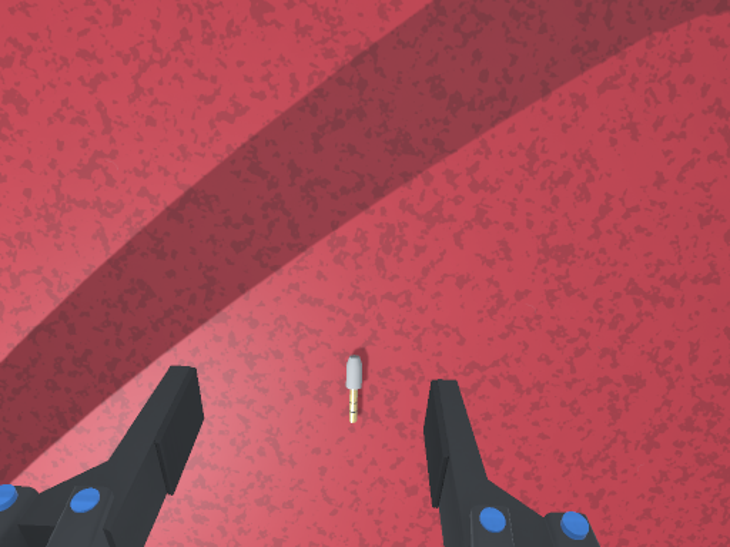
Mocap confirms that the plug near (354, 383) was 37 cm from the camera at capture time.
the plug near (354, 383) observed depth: 37 cm
